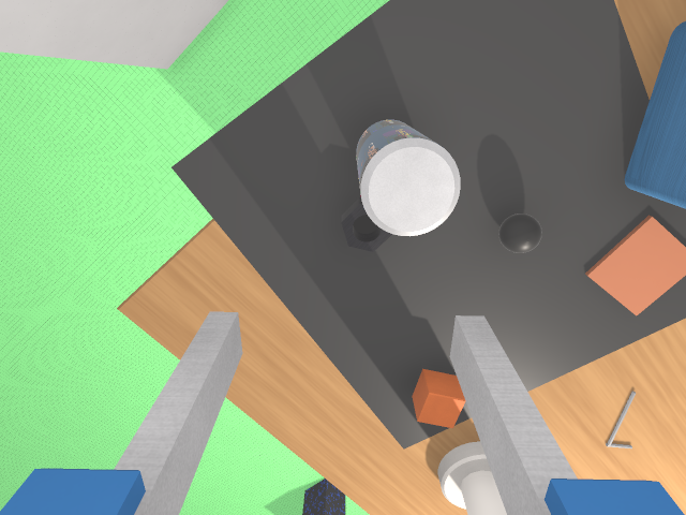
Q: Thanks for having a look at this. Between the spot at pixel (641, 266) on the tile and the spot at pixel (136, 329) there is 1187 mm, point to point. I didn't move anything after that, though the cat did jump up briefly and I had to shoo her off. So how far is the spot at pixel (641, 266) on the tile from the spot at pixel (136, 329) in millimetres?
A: 1187
